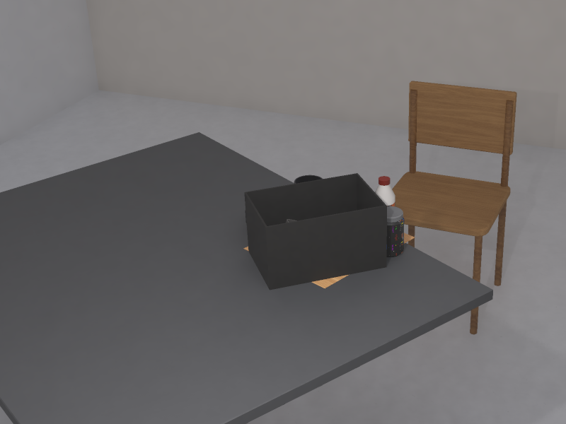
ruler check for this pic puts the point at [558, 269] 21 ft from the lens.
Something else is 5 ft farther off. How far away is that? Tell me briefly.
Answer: Going by the figure you gave, it's 26 ft.
